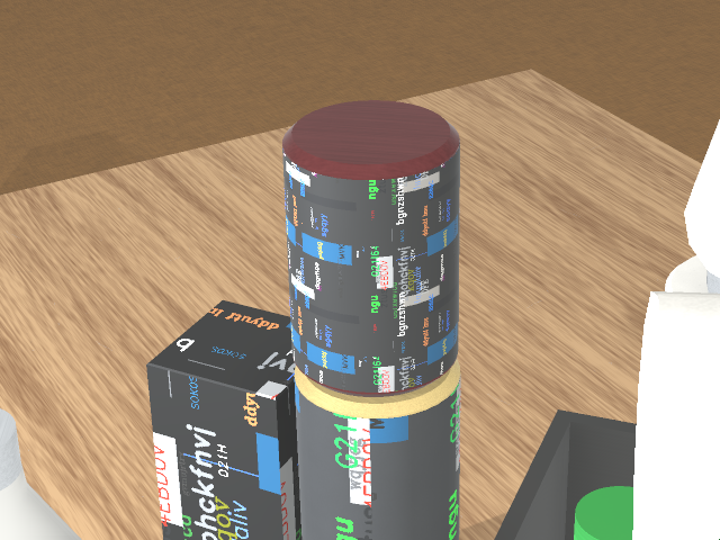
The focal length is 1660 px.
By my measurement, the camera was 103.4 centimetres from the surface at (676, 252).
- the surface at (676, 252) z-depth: 103.4 centimetres
